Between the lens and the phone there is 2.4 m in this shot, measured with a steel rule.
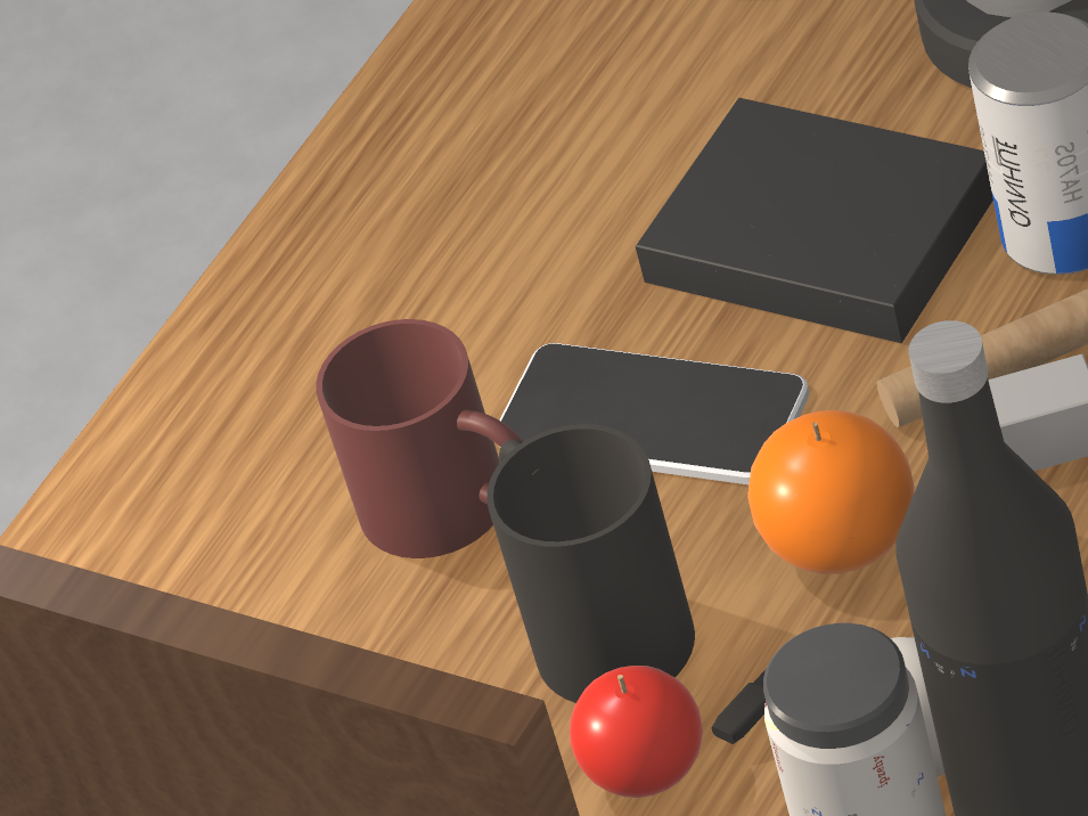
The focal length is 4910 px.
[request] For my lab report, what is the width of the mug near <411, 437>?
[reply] Approximately 0.08 m
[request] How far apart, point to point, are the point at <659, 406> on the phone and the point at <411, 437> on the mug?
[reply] Approximately 0.15 m
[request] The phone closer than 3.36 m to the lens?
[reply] Yes
